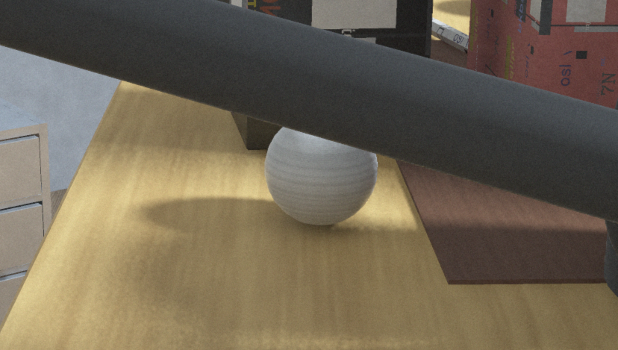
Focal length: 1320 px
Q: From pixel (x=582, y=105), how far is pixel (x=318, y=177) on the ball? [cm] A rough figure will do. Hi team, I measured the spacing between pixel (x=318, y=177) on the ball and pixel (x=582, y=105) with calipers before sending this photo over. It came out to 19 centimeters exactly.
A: 19 centimeters
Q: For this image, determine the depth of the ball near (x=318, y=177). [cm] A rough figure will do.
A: 44 centimeters
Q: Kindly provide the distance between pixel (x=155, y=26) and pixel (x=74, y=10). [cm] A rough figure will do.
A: 2 centimeters
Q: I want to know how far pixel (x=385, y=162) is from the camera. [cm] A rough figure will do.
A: 53 centimeters
